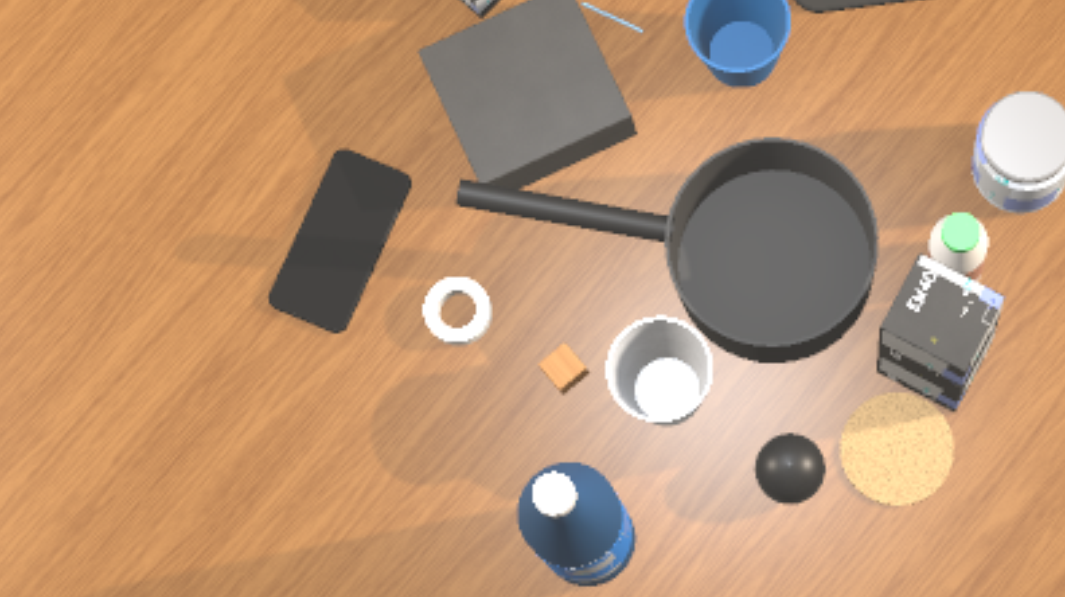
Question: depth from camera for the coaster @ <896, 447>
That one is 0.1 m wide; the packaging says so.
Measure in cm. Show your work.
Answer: True size ≈ 10.0 cm (as stated)
Opposite edges: (840, 449), (953, 449)
Size in the image = 953 - 840 = 113 px
Focal length ≈ 2980 px
Distance = focal length * true size / size in the image = 2980 * 10.0 / 113 = 263.7 cm
